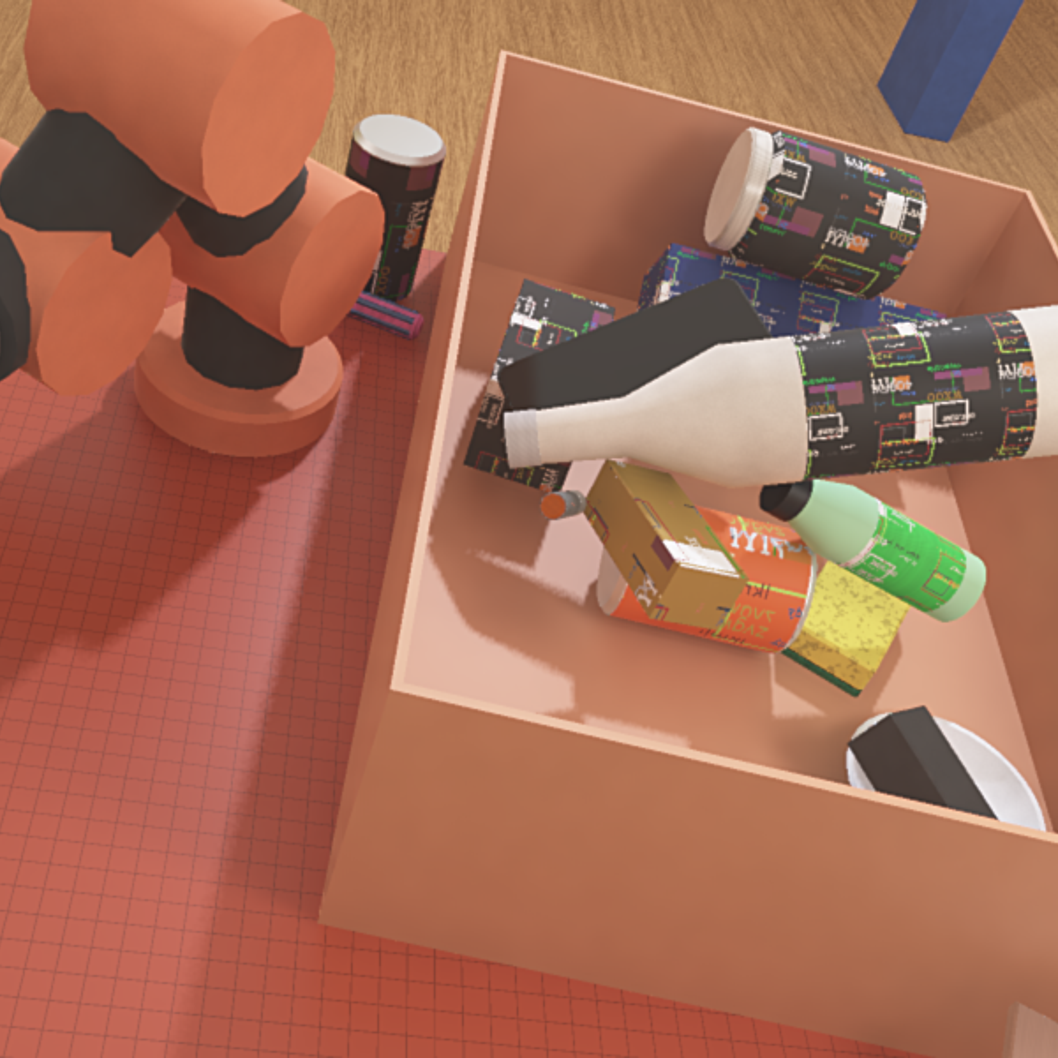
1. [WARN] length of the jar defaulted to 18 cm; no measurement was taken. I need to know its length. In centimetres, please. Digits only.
14
